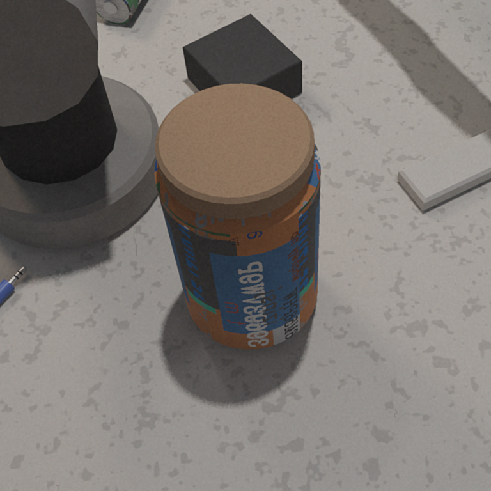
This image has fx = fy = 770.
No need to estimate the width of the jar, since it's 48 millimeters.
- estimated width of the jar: 48 millimeters
